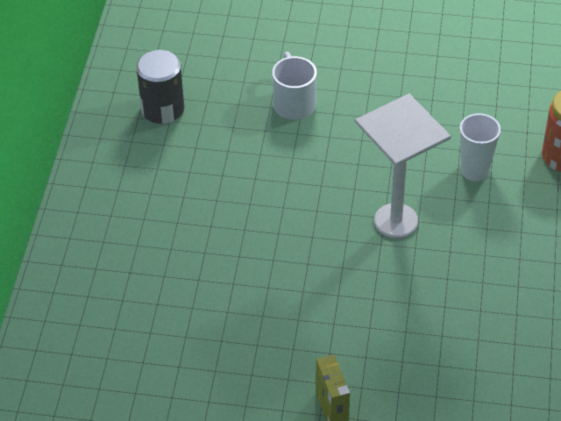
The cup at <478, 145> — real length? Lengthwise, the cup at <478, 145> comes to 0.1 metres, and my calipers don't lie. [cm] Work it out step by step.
Real size: about 10.0 cm (from the question)
No estimate is needed, so the answer is 10.0 cm.
